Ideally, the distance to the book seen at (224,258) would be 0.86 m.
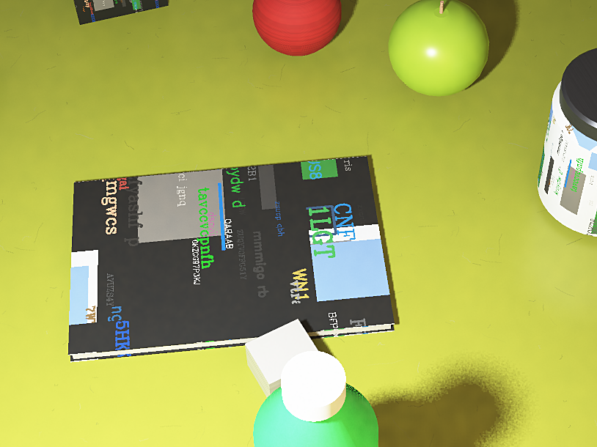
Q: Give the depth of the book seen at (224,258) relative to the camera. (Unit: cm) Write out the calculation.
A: Actual span ≈ 20.3 cm
Edges: (71, 272), (381, 242)
Span in the image = √((381 − 71)² + (272 − 242)²) = 311 px
Focal length ≈ 1230 px
Depth = focal length × actual span ÷ span in the image = 1230 × 20.3 ÷ 311 = 80.3 cm
